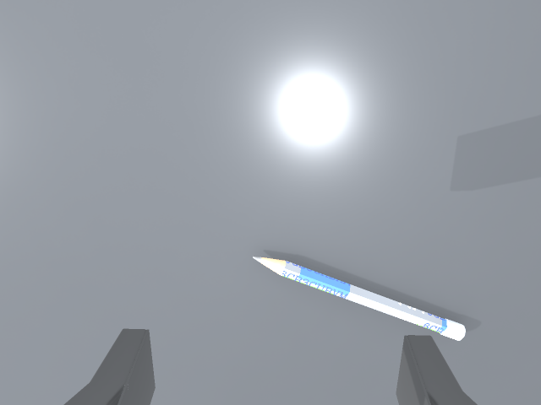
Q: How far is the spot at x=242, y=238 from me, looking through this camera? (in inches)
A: Around 8.5 inches.
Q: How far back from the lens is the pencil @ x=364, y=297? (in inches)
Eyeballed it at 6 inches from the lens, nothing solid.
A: It's 8.7 inches away.
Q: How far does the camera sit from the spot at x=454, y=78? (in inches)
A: 7.4 inches, roughly.
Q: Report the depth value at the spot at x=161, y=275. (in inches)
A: Estimated at 8.8 inches.
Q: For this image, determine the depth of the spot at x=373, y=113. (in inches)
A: About 7.6 inches.
